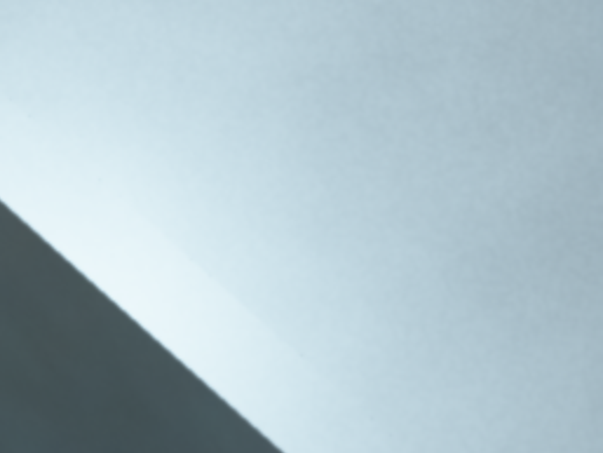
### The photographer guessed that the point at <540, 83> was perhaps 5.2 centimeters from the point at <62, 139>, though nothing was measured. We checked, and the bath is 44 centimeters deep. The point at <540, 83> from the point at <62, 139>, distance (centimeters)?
6 centimeters

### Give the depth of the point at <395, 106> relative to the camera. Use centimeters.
61.7 centimeters

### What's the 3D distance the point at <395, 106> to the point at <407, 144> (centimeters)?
0.5 centimeters

